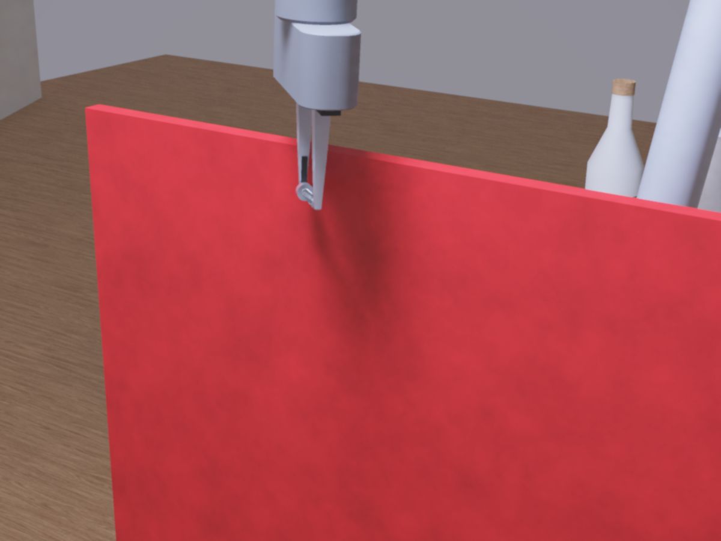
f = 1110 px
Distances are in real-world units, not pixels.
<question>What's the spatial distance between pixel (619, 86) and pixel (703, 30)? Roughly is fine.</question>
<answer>~49 cm</answer>
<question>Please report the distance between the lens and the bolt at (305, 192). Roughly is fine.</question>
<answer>~97 cm</answer>
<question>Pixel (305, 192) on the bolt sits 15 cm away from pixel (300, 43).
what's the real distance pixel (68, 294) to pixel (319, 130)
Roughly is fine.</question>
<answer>~275 cm</answer>
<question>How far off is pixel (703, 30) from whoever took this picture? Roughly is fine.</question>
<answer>~96 cm</answer>
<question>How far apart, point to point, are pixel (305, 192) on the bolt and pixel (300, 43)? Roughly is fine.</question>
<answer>15 cm</answer>
